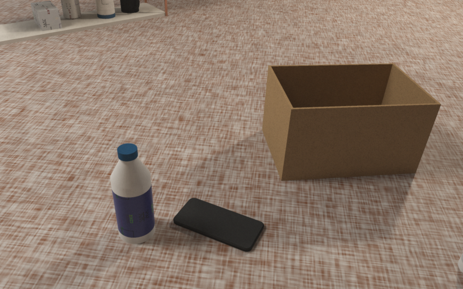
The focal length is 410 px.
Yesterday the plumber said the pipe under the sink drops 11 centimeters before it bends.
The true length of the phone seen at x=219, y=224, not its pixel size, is 15.2 centimeters.
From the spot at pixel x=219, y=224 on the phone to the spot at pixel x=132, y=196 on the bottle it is 17.3 centimeters.
